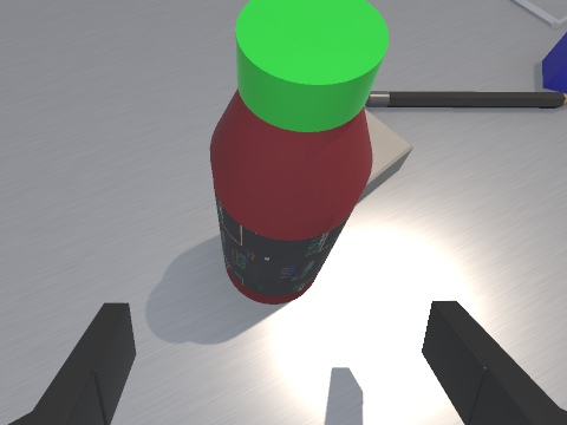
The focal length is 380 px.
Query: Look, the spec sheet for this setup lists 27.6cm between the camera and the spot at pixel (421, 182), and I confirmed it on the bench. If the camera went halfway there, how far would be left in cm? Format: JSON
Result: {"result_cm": 13.8}
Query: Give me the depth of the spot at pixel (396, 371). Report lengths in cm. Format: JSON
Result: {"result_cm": 21.6}
